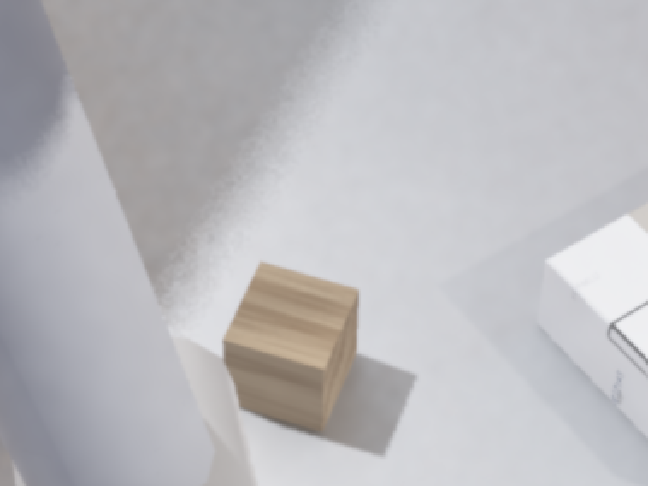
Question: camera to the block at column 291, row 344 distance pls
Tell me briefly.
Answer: Maybe 762 millimeters.

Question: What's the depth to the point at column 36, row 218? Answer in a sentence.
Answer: It's about 441 millimeters away.

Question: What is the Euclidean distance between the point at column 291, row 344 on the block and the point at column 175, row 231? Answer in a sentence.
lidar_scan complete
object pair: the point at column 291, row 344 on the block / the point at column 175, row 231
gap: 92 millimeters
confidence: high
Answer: I get 92 millimeters.

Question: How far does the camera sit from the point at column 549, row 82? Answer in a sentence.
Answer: The camera is 847 millimeters from the point at column 549, row 82.

